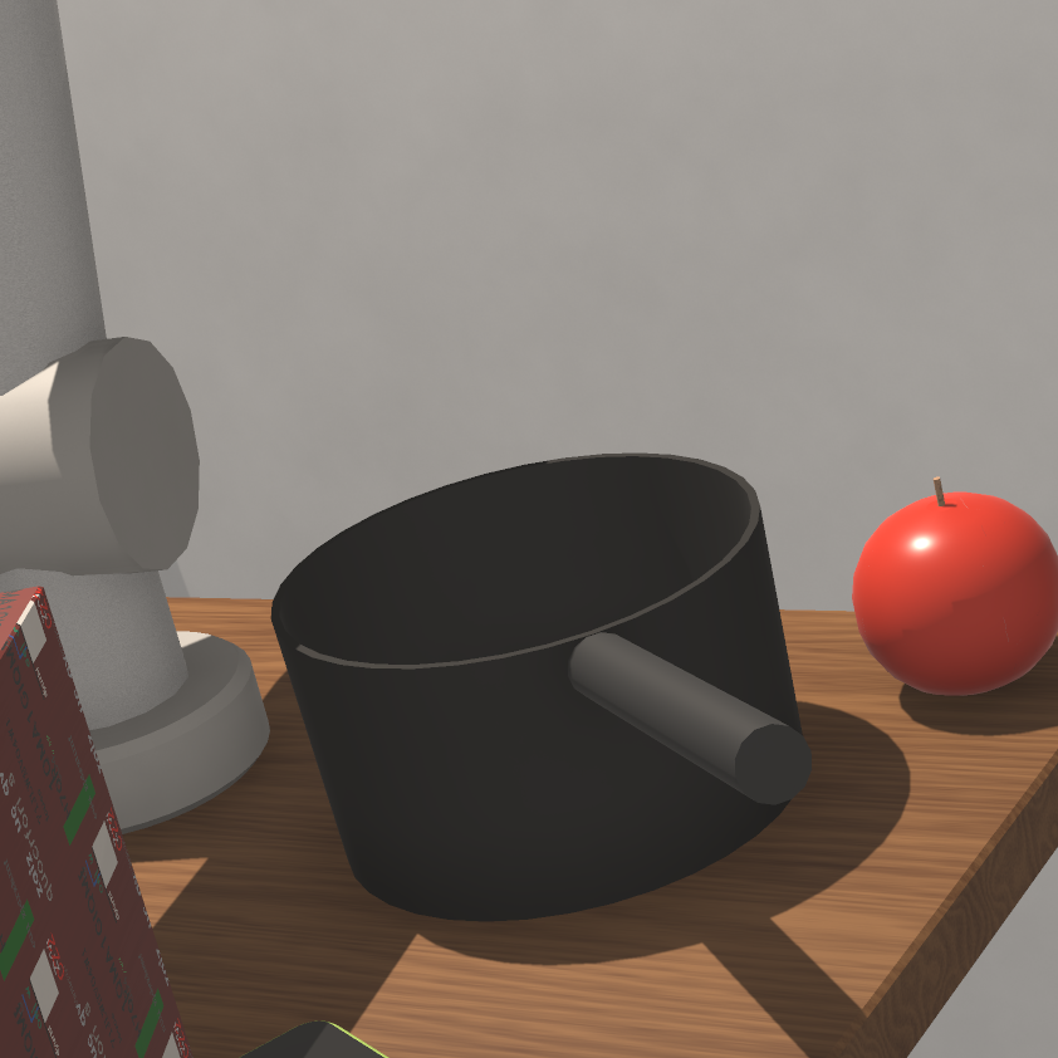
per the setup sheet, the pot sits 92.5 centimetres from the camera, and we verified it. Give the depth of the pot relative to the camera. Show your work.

Distance from the camera ≈ 92.5 cm (your figure)
No estimate is needed, so the answer is 92.5 cm.
